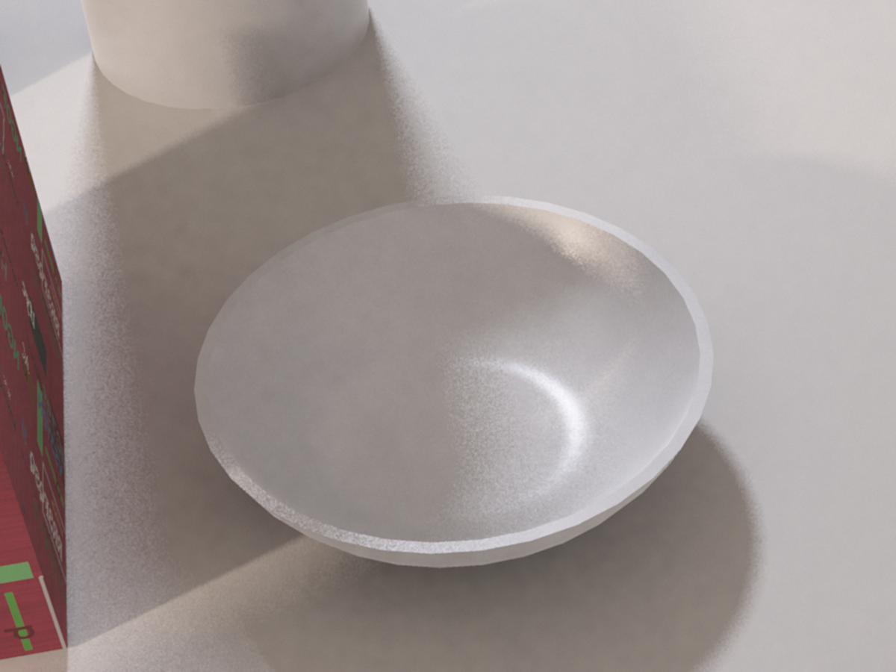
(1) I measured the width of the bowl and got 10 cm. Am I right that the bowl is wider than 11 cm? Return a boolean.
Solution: false
